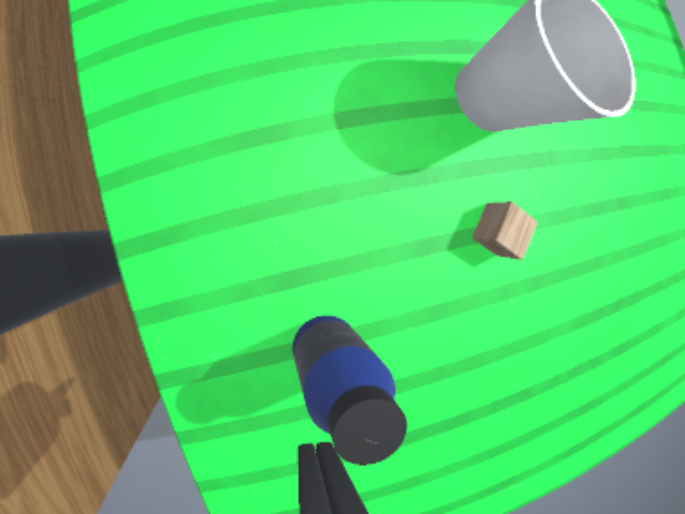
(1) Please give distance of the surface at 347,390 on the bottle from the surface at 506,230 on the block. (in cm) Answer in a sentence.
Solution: It comes to 15.1 cm.
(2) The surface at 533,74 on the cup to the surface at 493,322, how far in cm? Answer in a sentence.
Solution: They're about 17.4 cm apart.
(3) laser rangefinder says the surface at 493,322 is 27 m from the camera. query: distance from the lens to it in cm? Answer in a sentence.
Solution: 27 m can't be right. It looks like about 27.1 cm.
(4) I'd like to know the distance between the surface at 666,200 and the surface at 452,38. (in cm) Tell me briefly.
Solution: Estimated: 28.6 cm.
